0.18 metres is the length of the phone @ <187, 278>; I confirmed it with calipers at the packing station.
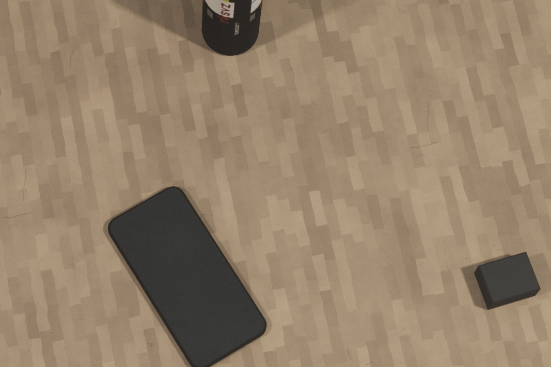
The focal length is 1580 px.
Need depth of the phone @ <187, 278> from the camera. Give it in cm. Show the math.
Physical size ≈ 18.0 cm (your figure)
Edges: (141, 203), (233, 352)
Apparent size = √((233 - 141)² + (352 - 203)²) = 175 px
Depth = focal length × physical size / apparent size = 1580 × 18.0 / 175 = 162.5 cm
